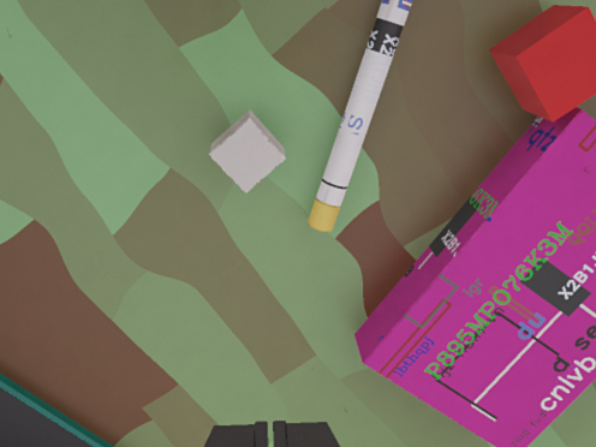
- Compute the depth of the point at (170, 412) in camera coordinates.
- 0.337 m.
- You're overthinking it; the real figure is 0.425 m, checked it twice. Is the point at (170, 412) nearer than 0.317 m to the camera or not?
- No.
